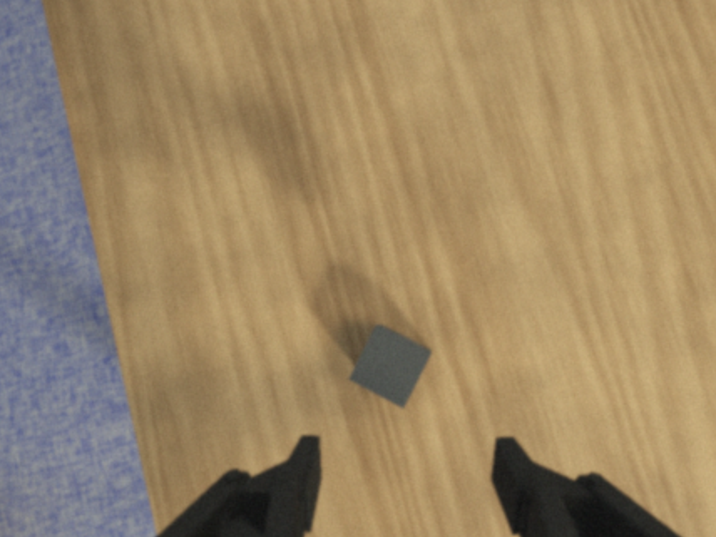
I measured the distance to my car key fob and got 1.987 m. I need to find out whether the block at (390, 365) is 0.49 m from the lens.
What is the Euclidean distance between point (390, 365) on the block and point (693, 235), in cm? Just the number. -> 19.9
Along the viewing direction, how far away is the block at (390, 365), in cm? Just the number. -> 20.9
